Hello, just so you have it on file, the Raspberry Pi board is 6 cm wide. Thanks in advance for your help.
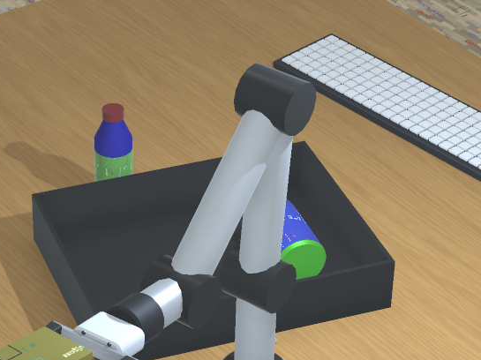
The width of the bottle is 5 cm.
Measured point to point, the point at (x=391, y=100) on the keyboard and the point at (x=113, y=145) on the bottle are 50 cm apart.
